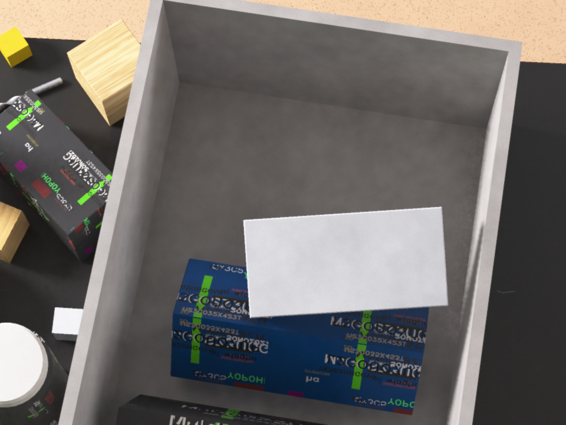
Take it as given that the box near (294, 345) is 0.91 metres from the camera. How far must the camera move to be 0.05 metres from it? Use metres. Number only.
0.86
